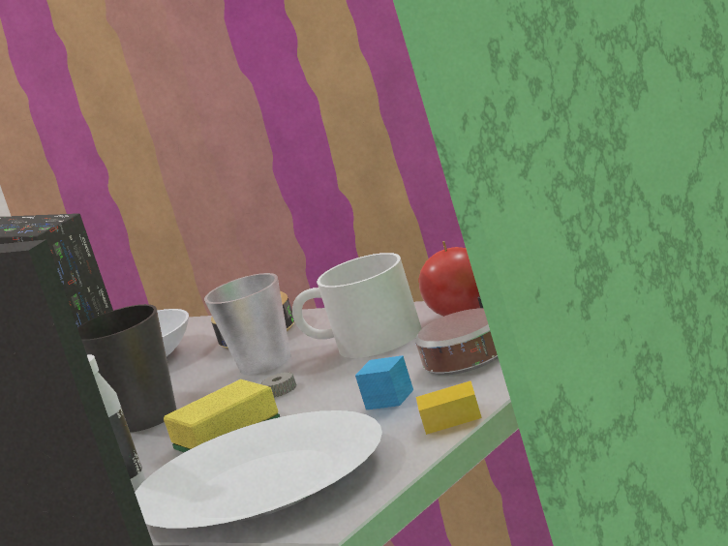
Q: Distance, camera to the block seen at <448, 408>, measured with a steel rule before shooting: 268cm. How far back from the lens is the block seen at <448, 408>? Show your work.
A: Depth = 268.0 cm (from the question)
Answer: 268.0 cm
